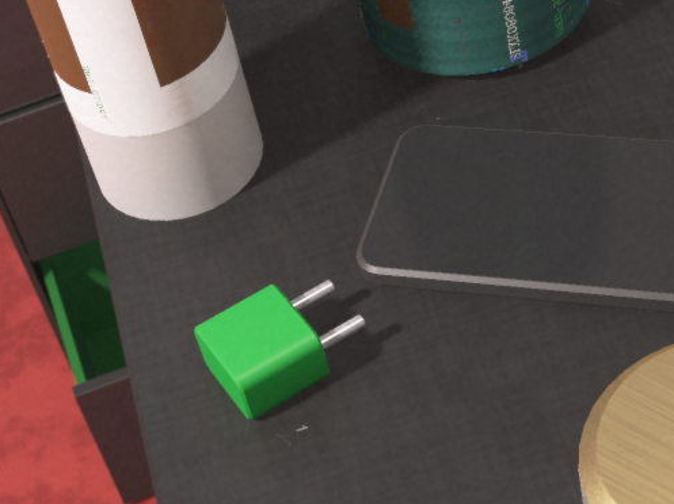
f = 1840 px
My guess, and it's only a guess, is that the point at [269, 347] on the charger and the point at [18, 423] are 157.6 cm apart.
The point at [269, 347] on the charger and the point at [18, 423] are 113.9 cm apart.
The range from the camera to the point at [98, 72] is 58.6 cm.
